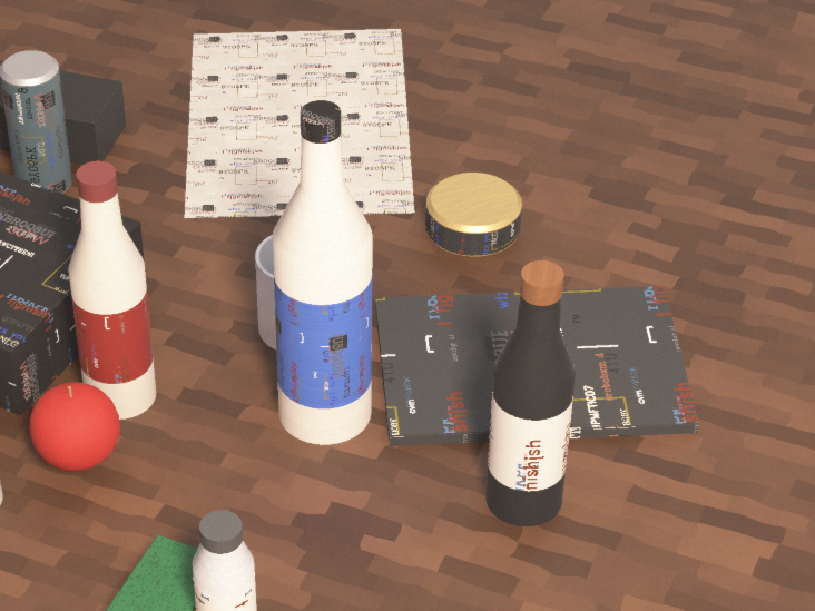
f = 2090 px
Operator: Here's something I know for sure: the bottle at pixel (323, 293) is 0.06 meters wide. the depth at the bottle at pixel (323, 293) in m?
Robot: 1.29
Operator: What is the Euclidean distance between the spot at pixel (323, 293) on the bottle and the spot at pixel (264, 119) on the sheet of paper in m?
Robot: 0.39
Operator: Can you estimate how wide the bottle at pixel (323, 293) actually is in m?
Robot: 0.06
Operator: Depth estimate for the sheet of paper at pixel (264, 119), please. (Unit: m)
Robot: 1.64
